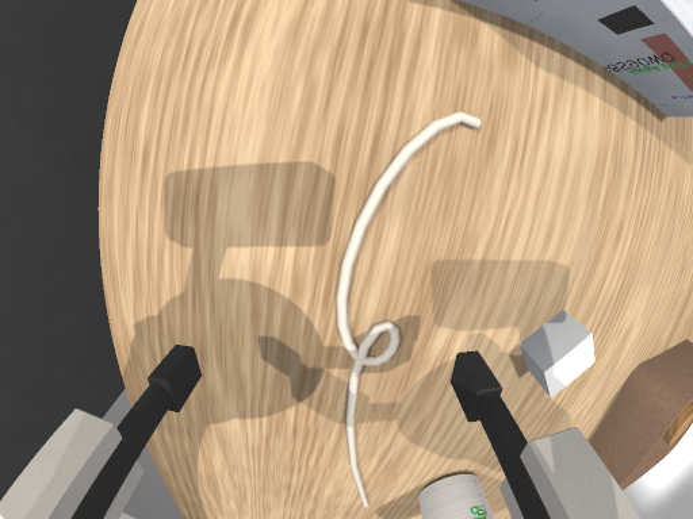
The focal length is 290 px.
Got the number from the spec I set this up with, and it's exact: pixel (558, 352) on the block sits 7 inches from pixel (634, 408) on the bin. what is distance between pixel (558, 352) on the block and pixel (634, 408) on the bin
Going straight from pixel (558, 352) on the block to pixel (634, 408) on the bin covers 7 inches.
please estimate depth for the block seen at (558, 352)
The distance from the camera to the block seen at (558, 352) is 4.7 inches.
